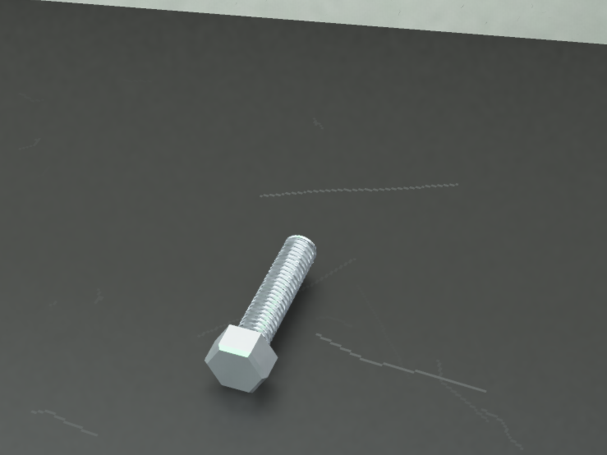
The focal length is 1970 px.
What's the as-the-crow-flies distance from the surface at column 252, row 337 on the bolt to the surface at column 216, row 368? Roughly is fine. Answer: Taking depth into account, the surface at column 252, row 337 on the bolt and the surface at column 216, row 368 are 1 cm apart.
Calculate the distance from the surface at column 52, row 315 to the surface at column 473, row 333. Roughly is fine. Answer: The surface at column 52, row 315 and the surface at column 473, row 333 are 9 cm apart.
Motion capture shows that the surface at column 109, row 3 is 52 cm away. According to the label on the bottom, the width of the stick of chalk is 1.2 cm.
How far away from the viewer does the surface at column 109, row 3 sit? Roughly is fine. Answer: Relative to the camera, the surface at column 109, row 3 sits at a depth of 52 cm.
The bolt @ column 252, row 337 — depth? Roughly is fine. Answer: In camera coordinates, the bolt @ column 252, row 337 has a depth of 41 cm.
